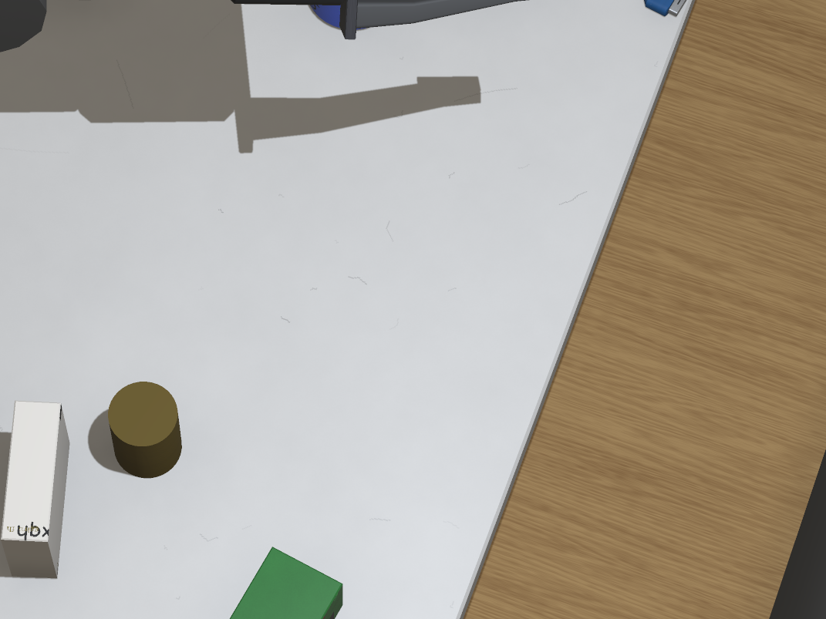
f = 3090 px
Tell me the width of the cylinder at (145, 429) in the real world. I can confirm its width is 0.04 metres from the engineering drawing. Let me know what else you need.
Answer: I'll go with the given 0.04 metres.
